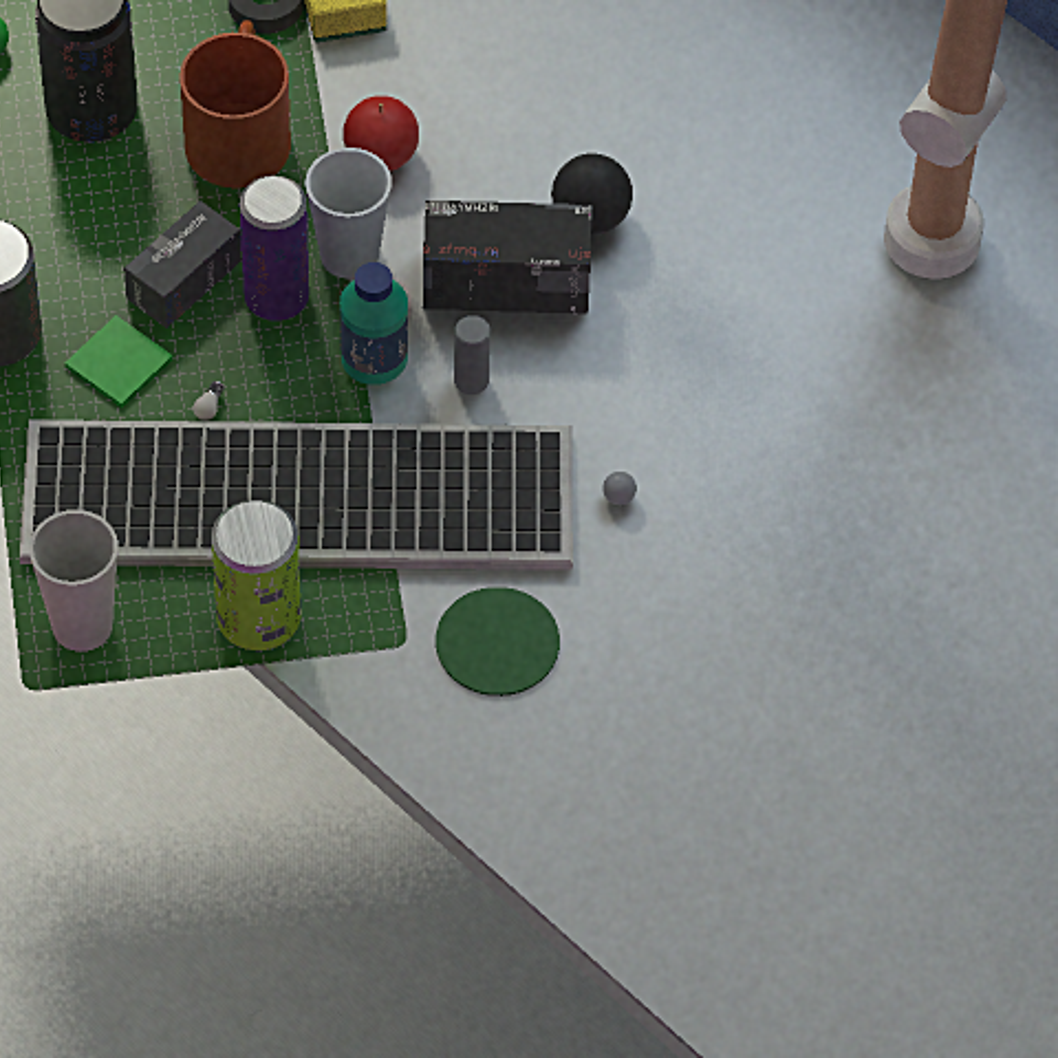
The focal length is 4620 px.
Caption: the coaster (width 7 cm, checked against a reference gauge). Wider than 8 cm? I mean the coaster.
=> No
